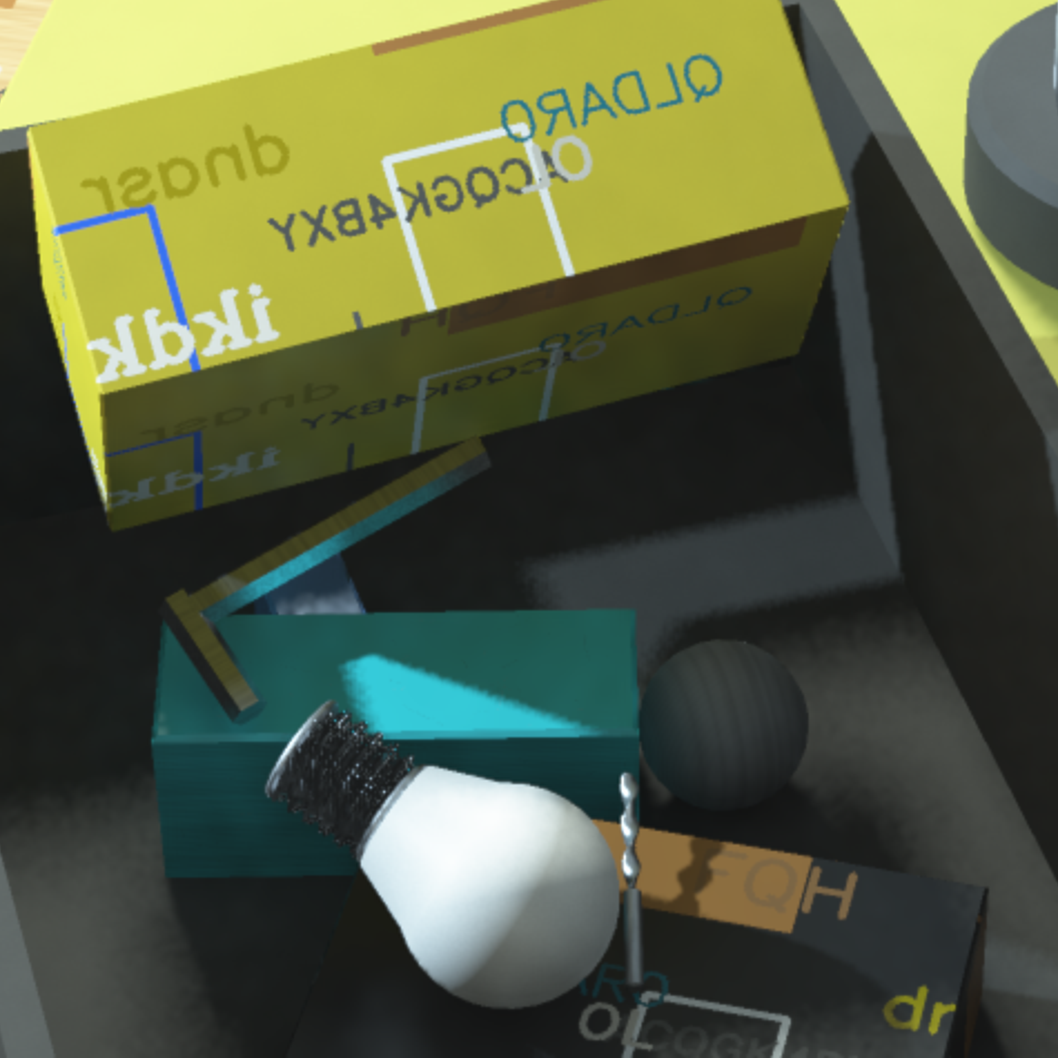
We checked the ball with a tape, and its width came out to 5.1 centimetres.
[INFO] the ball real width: 5.1 centimetres
